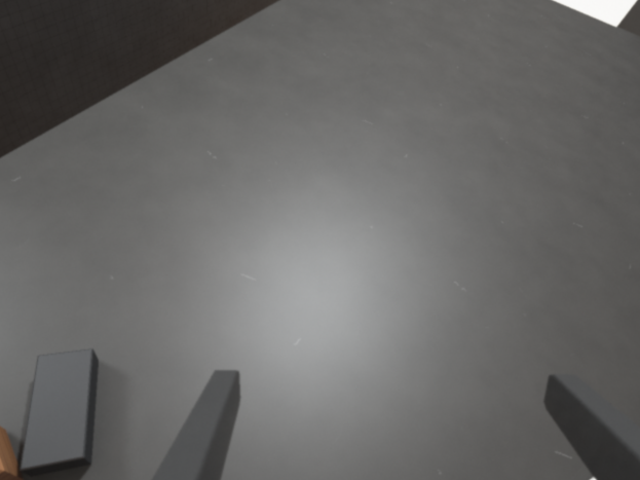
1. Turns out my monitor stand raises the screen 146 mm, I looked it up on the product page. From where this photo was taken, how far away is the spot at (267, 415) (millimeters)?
289 mm
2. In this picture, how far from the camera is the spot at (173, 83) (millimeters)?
492 mm
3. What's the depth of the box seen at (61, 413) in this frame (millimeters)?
244 mm
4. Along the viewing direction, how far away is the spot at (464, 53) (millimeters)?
723 mm
